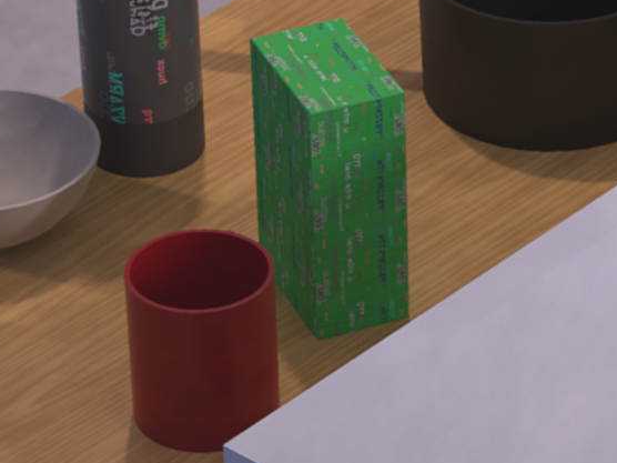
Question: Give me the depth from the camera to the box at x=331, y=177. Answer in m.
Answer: 2.29 m

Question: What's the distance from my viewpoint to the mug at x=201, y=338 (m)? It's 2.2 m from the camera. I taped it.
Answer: 2.2 m

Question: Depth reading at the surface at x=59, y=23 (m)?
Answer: 4.07 m

